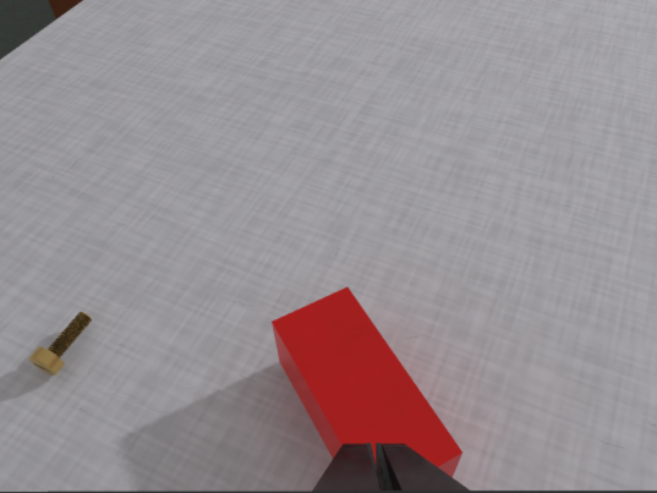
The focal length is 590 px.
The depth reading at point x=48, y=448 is 27.1 centimetres.
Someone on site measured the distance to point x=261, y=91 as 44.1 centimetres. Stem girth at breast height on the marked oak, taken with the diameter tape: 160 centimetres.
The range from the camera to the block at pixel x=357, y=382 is 24.5 centimetres.
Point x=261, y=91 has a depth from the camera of 44.1 centimetres.
